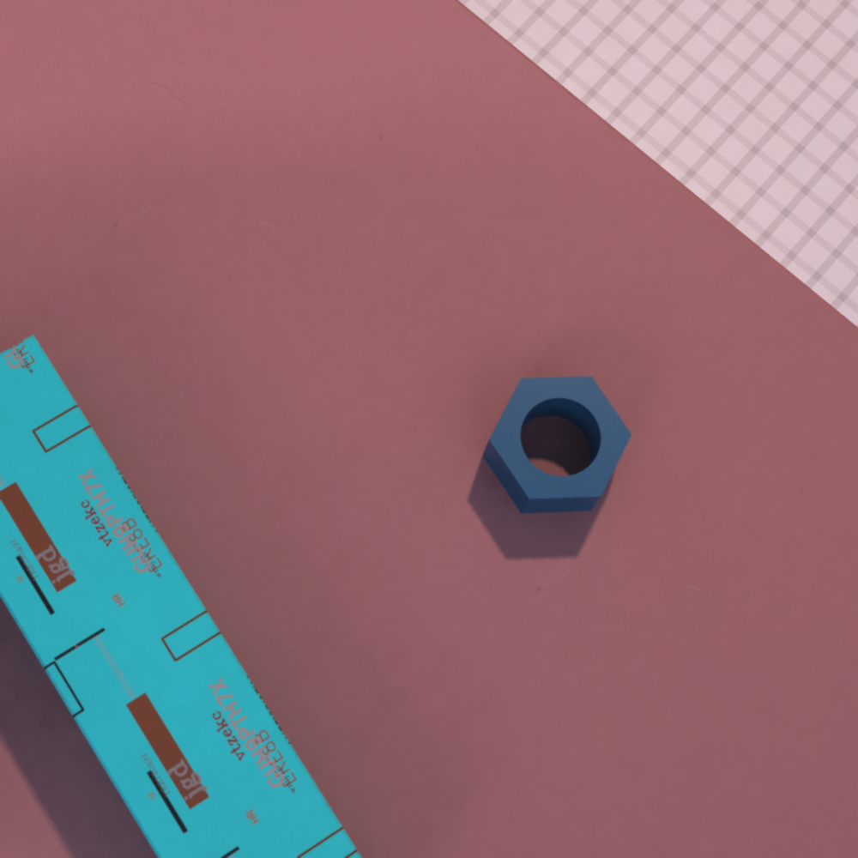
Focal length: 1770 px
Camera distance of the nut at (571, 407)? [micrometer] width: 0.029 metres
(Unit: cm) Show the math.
Real size = 2.9 cm (your figure)
Opposite edges: (501, 416), (612, 472)
Size in the image = √((612 - 501)² + (472 - 416)²) = 124 px
Distance = focal length × real size / size in the image = 1770 × 2.9 / 124 = 41.4 cm
